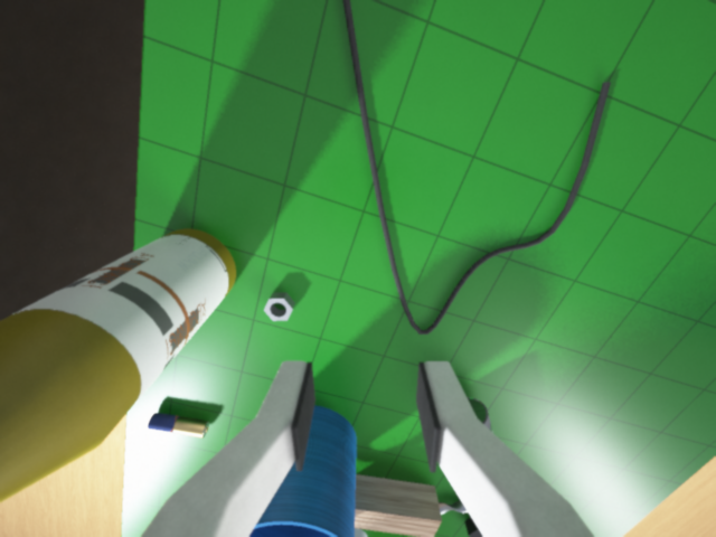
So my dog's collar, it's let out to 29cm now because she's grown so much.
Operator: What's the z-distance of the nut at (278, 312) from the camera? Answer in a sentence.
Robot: The depth of the nut at (278, 312) is 24.5cm.
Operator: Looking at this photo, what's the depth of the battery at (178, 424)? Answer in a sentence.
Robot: The battery at (178, 424) has a depth from the camera of 28.6cm.
